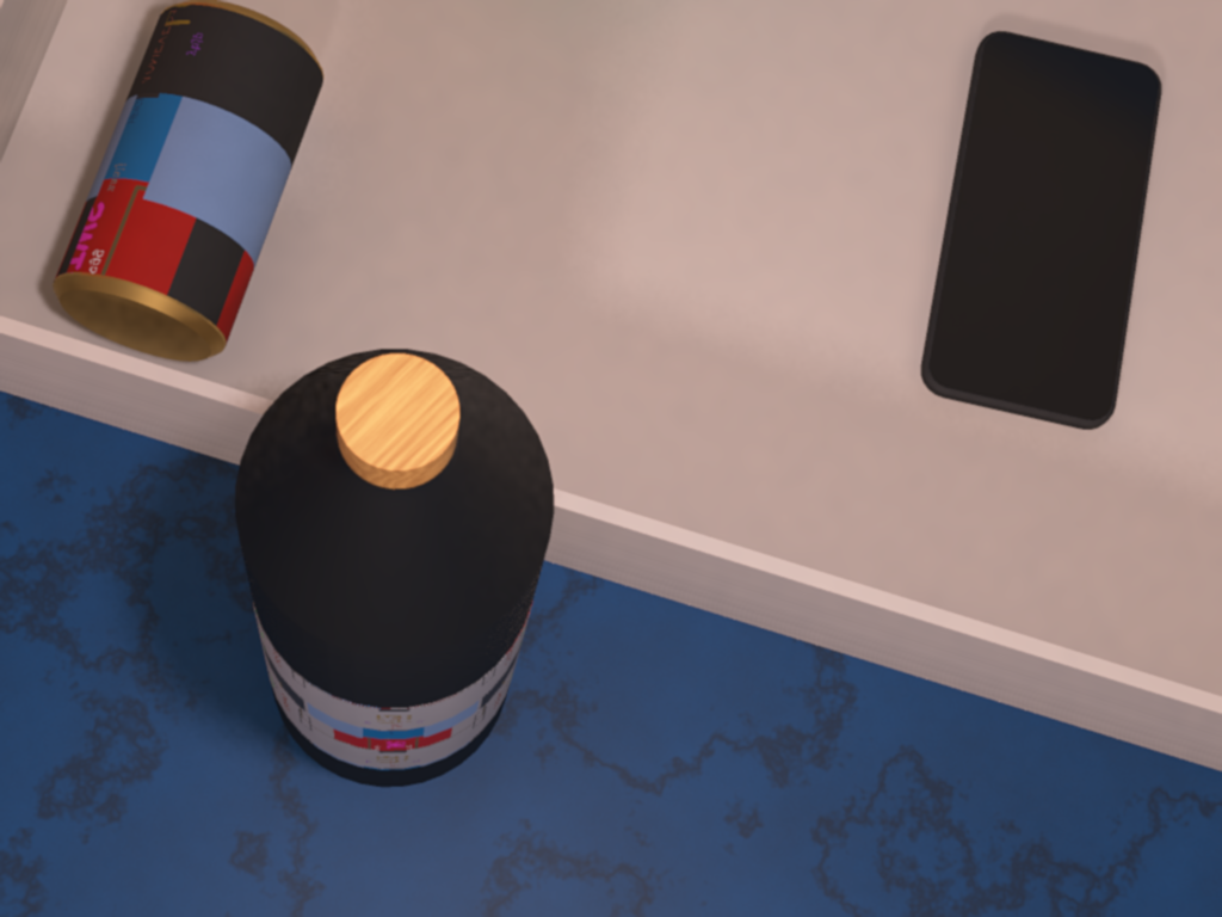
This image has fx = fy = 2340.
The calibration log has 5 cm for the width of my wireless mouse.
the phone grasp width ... 8 cm
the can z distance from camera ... 84 cm
